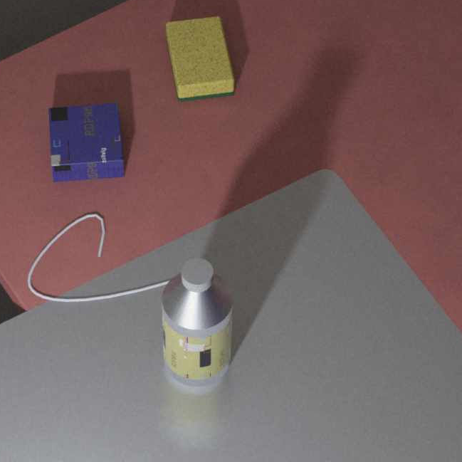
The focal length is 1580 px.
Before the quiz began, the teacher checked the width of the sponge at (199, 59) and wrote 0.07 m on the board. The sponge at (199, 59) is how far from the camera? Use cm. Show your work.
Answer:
True size: about 7.0 cm (given)
Endpoints: (171, 64), (228, 53)
Size in pixels = sqrt((228 - 171)^2 + (64 - 53)^2) = 58 px
Distance = focal length * true size / size in pixels = 1580 * 7.0 / 58 = 190.7 cm
